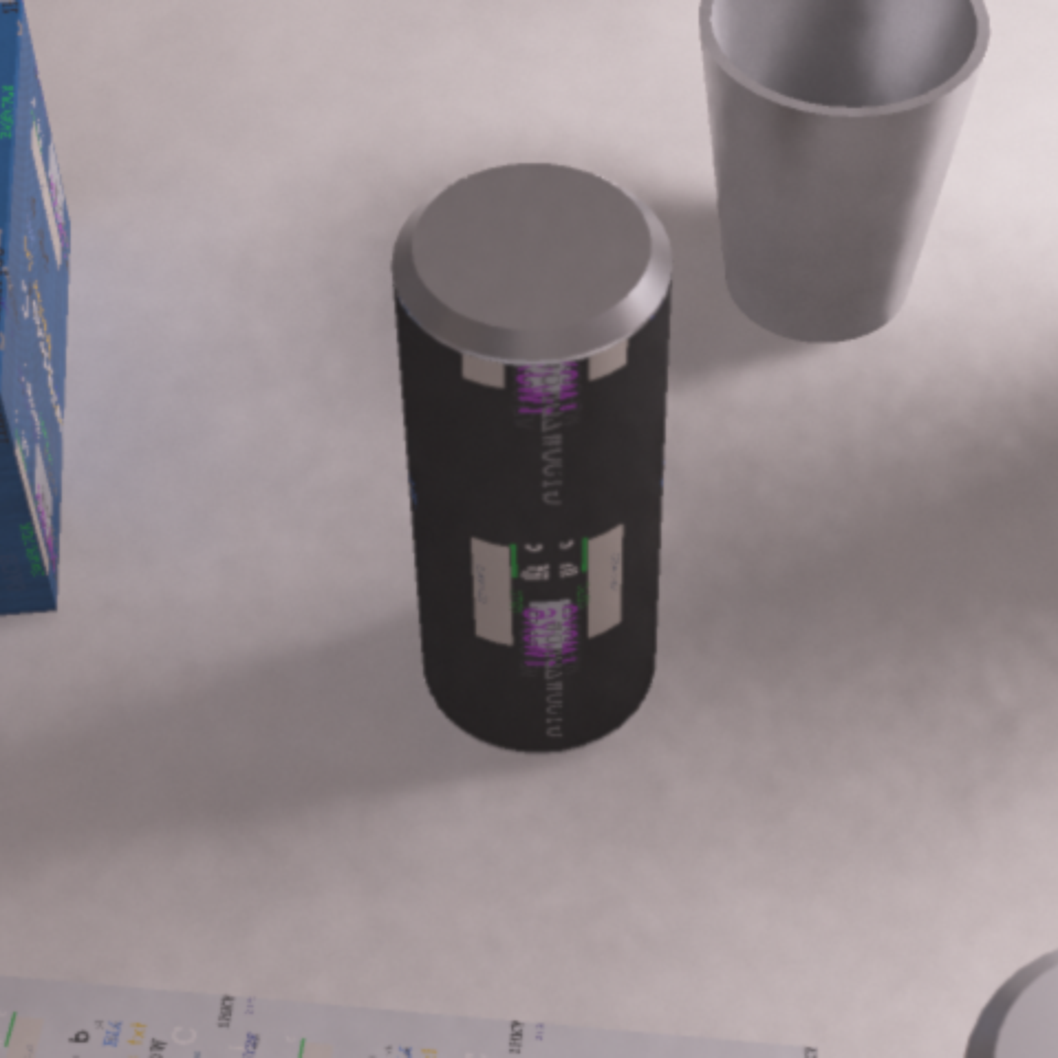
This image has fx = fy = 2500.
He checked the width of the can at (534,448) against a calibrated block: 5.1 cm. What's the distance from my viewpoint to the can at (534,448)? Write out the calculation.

Real size ≈ 5.1 cm (given)
Edge pixels: (406, 459), (662, 459)
Size in the image = 662 - 406 = 256 px
Distance = focal length × real size / size in the image = 2500 × 5.1 / 256 = 49.8 cm
